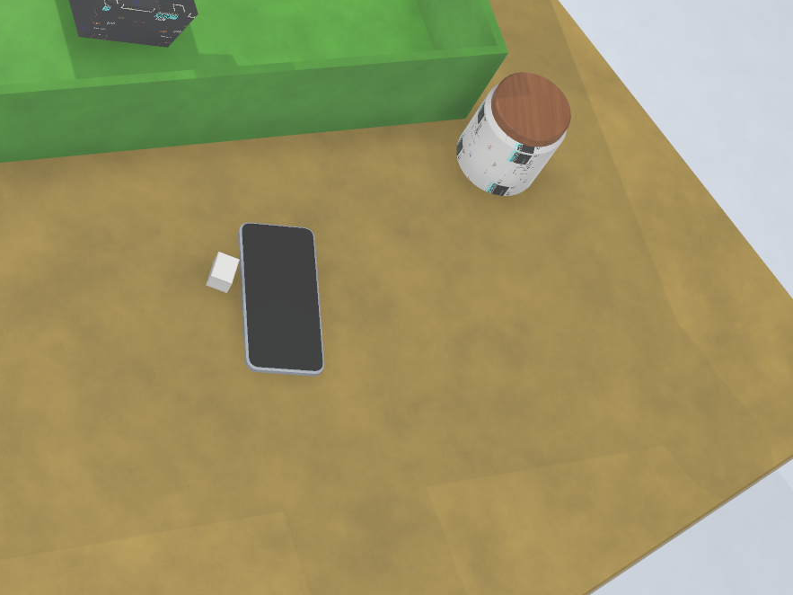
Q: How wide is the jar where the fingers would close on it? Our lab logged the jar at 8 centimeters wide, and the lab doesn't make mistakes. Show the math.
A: Physical size = 8.0 cm (given)
No estimate is needed, so the answer is 8.0 cm.
